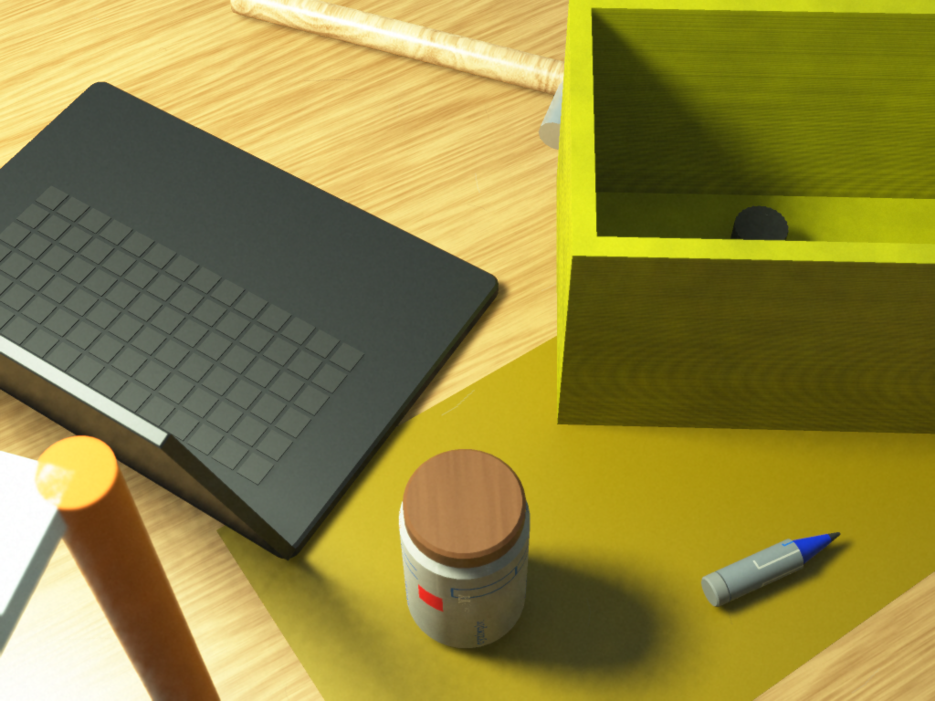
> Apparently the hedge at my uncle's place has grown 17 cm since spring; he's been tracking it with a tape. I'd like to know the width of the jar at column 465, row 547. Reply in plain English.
Probably around 6.4 cm.
